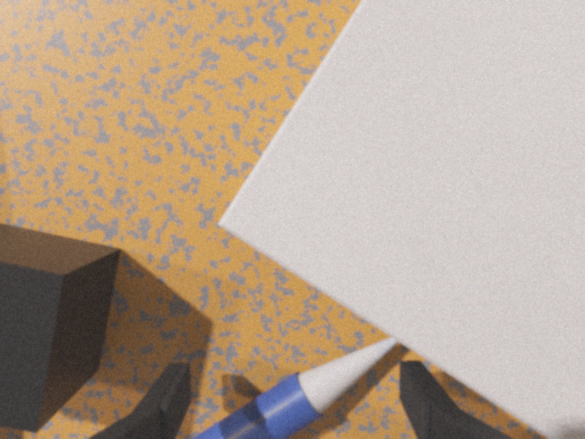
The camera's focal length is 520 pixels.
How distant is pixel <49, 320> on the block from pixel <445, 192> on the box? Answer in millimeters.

96 mm.

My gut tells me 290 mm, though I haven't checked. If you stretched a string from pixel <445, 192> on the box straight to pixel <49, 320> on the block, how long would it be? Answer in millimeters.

96 mm.

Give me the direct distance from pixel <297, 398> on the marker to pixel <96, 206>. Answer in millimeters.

85 mm.

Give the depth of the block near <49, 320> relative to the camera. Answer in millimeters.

125 mm.

